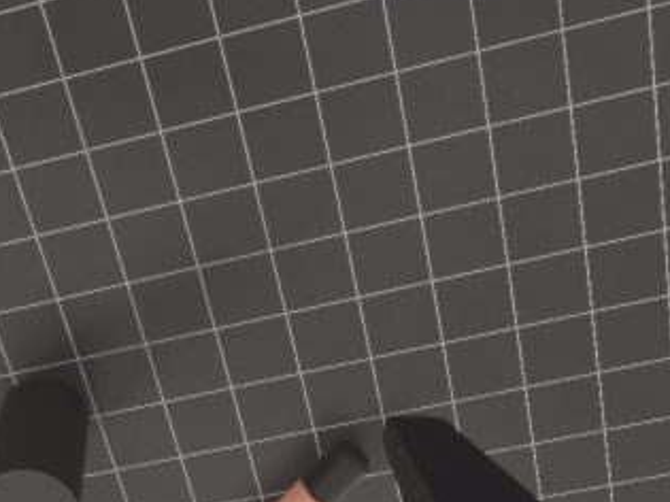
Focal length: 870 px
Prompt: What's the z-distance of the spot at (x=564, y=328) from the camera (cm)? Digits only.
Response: 18.8

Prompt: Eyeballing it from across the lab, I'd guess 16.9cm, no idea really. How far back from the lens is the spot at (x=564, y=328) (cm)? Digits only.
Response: 18.8

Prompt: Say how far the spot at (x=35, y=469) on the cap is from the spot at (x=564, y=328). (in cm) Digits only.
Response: 10.5

